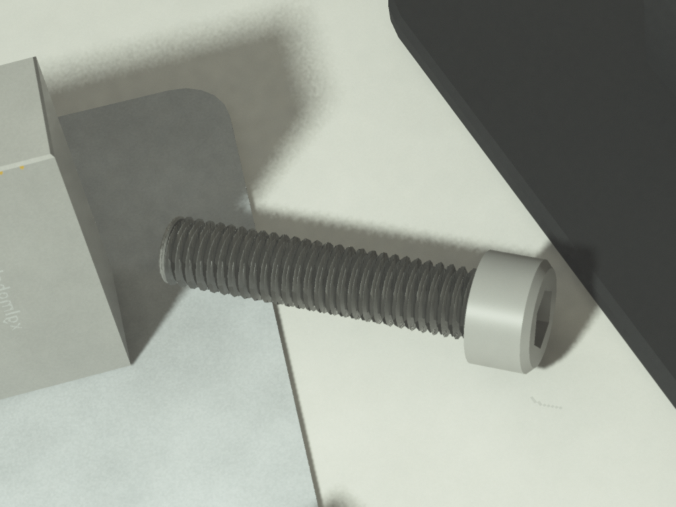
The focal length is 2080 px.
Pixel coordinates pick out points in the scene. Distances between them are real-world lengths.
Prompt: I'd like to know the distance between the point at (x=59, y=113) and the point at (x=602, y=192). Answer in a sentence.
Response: The distance is about 175mm.

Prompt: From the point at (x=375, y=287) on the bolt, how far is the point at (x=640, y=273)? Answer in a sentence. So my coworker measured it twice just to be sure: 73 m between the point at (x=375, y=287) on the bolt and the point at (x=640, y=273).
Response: It looks closer to 73mm, so I'd double-check that 73 m.

